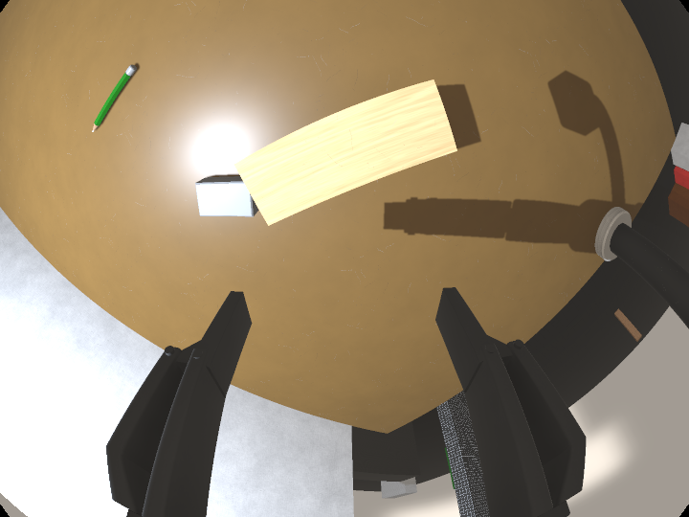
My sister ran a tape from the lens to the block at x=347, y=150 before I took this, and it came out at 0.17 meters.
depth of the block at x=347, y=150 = 0.17 meters
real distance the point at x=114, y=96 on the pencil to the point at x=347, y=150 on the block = 0.28 meters
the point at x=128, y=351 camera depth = 0.445 meters
